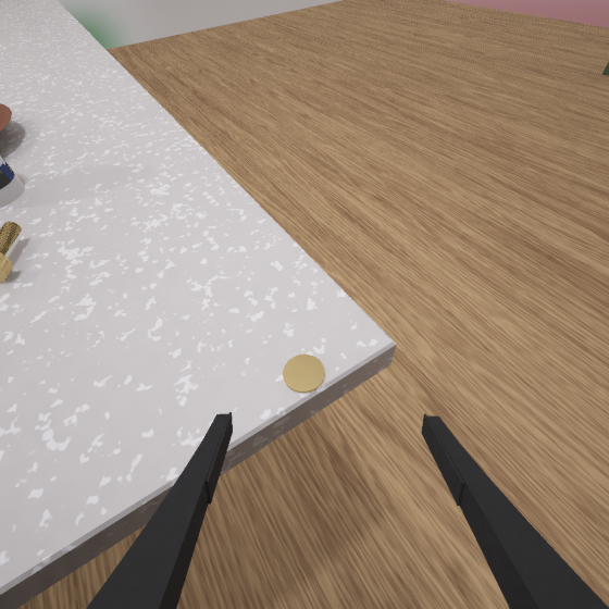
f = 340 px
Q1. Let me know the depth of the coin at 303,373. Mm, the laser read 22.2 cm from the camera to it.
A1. 22.2 cm

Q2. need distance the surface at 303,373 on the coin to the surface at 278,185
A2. ~182.3 cm

